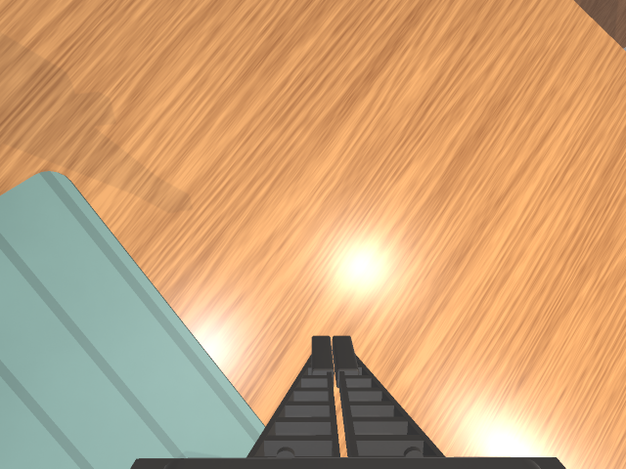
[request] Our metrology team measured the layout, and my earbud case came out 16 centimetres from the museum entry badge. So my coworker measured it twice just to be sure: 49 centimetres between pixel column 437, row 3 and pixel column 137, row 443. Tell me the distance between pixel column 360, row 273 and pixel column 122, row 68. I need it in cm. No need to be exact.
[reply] About 27 centimetres
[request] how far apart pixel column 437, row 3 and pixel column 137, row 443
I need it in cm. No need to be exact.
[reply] 49 centimetres
